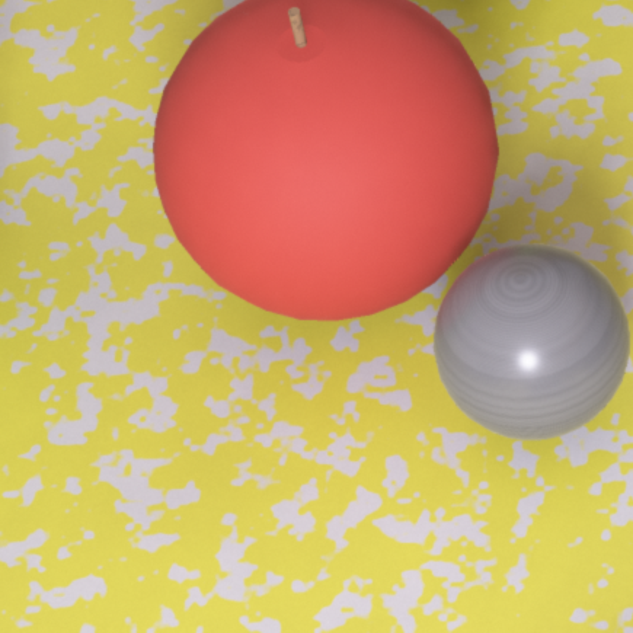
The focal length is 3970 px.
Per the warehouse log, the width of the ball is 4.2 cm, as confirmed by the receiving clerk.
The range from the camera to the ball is 84.5 cm.
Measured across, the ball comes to 4.2 cm.
